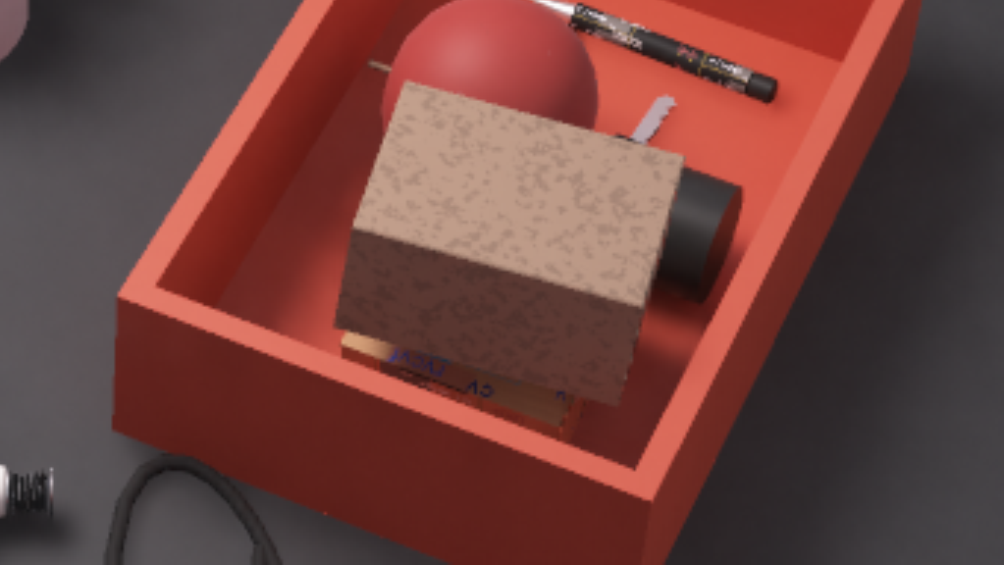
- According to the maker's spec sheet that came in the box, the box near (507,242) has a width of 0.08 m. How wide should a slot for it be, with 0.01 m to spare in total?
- Going by the figure you gave, it's 0.09 m.
